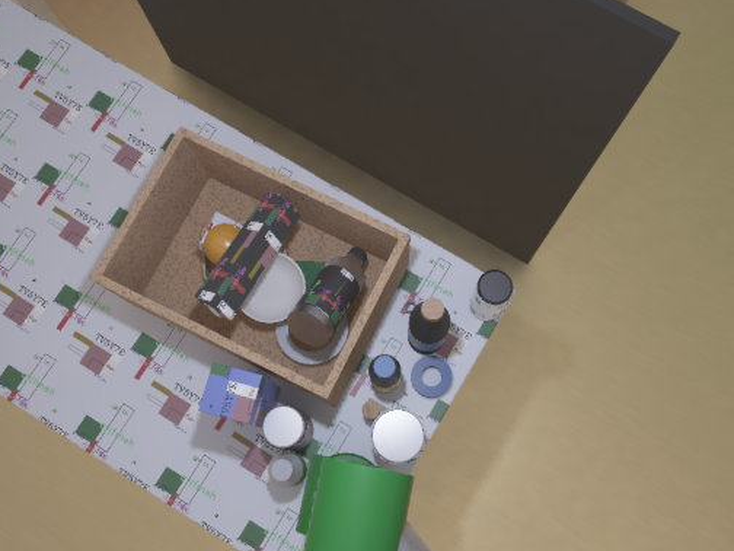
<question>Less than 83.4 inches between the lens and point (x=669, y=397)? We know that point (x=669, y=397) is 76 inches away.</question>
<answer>yes</answer>
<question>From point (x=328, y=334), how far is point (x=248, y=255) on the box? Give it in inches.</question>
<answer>approx. 5.7 inches</answer>
